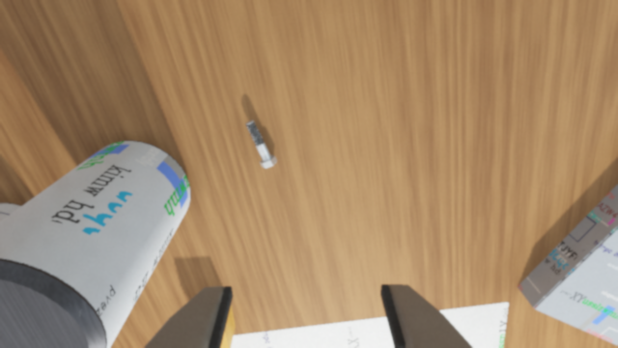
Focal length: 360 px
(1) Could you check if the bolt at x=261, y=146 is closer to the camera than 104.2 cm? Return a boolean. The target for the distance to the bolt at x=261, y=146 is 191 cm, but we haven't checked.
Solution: True.
